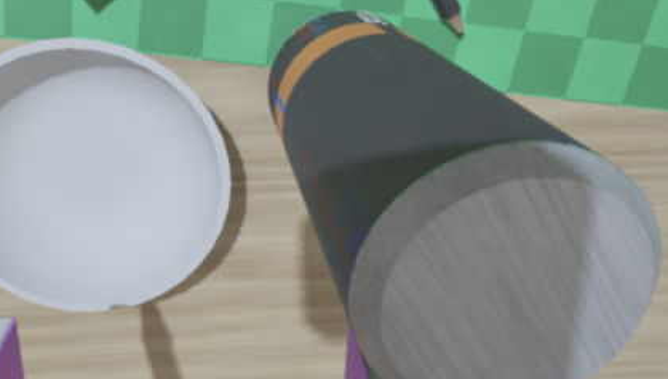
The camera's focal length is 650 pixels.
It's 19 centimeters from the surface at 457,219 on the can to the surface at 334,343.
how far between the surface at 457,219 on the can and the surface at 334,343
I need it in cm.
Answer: 19cm
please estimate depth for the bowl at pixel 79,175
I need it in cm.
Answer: 22.5cm
